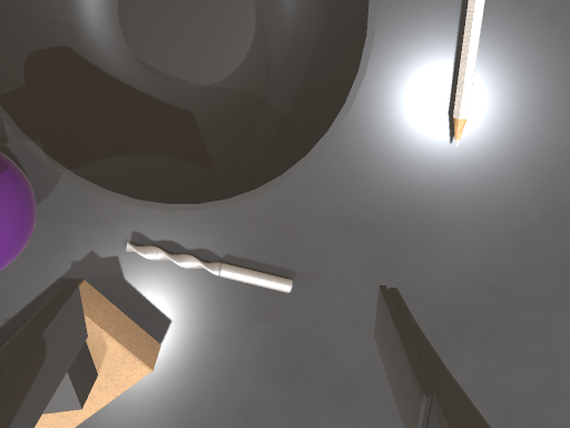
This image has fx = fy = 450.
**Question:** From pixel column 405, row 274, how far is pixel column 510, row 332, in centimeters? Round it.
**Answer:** 8

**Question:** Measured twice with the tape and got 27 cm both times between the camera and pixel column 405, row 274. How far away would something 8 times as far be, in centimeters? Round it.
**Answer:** 216

